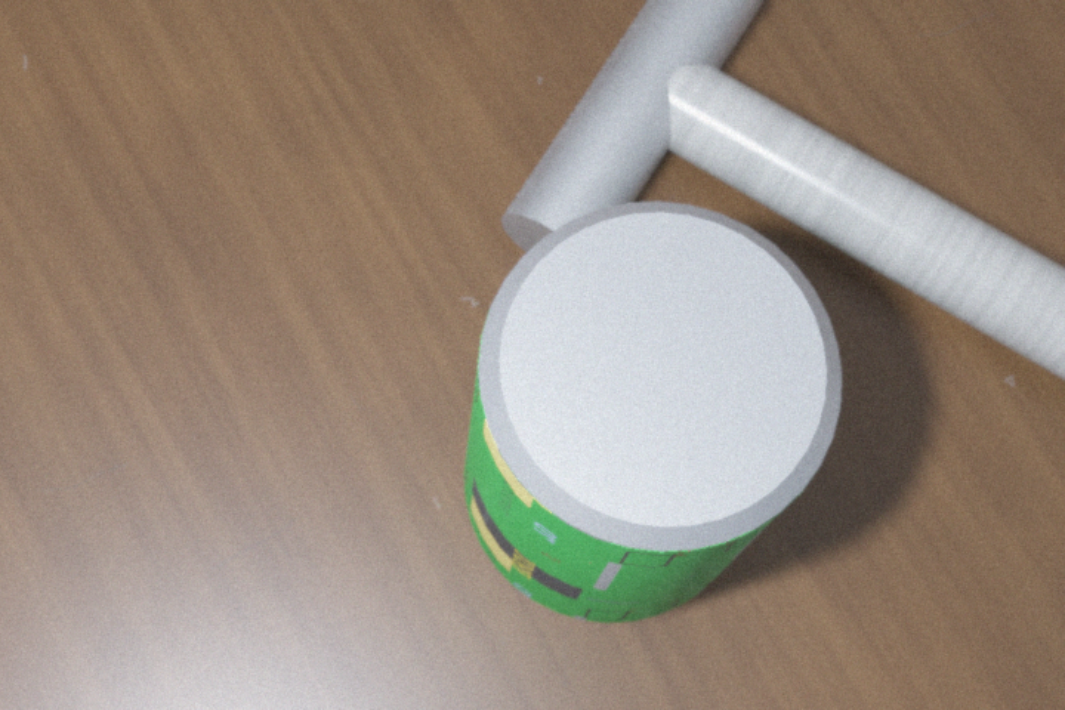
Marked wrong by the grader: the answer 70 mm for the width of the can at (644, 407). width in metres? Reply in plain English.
The width of the can at (644, 407) is 0.072 m.

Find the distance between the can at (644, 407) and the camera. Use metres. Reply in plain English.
The distance from the camera to the can at (644, 407) is 0.352 m.

